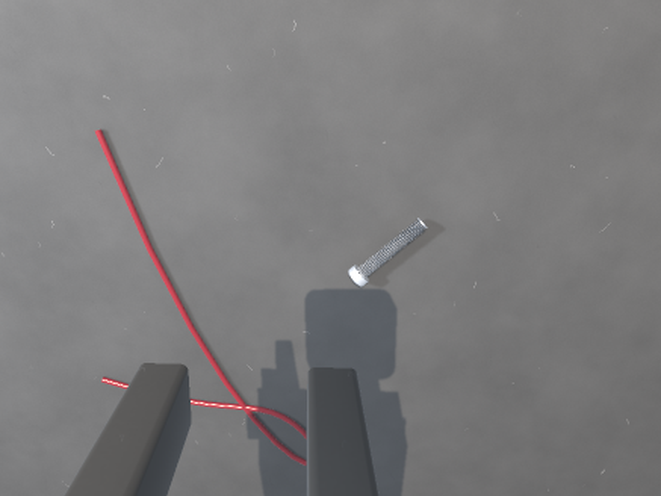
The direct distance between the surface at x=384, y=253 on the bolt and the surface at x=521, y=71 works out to 11.8 cm.
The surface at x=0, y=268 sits 25.3 cm from the camera.
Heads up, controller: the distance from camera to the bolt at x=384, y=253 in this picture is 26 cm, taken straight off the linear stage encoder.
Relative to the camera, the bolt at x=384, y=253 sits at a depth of 26 cm.
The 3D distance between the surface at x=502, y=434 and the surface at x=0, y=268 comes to 36 cm.
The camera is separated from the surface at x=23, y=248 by 25.8 cm.
